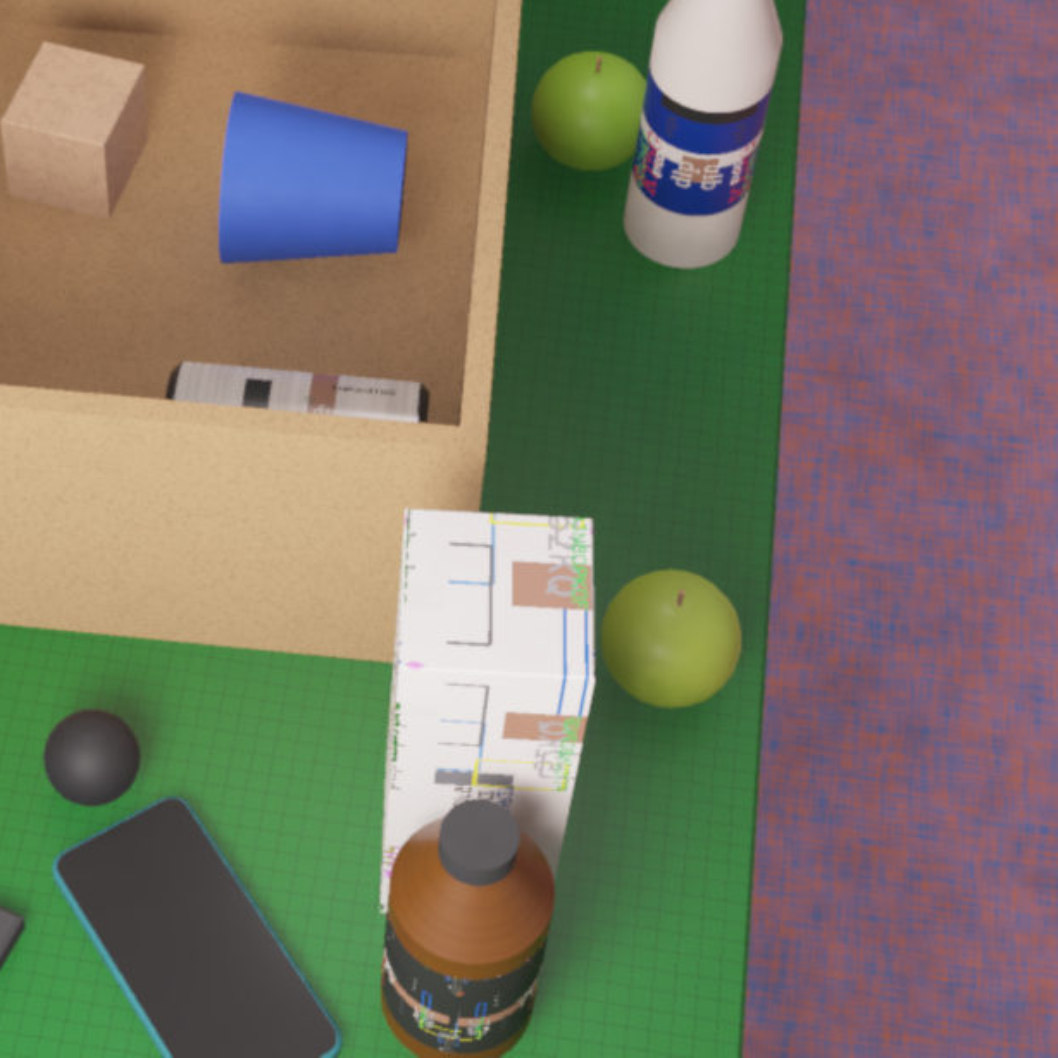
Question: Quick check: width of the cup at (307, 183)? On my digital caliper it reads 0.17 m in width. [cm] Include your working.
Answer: Real size = 17.0 cm, as given
Answer: 17.0 cm
